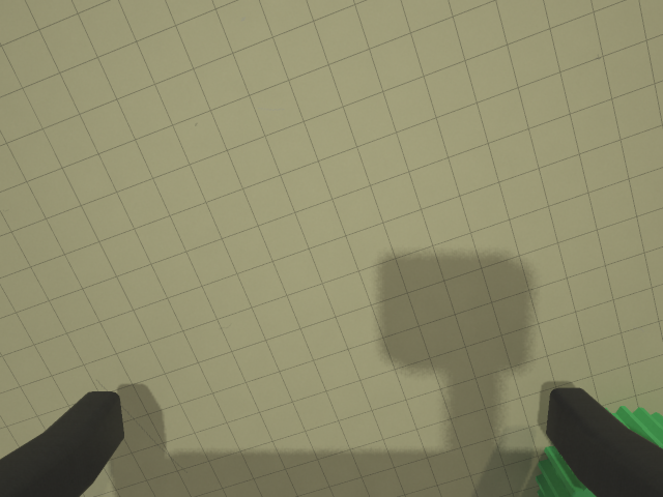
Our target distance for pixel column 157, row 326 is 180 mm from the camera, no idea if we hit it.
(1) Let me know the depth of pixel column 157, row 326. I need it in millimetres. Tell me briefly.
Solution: Depth: 135 mm.
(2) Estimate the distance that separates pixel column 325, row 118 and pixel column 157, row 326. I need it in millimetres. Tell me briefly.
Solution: Around 70 mm, point to point.
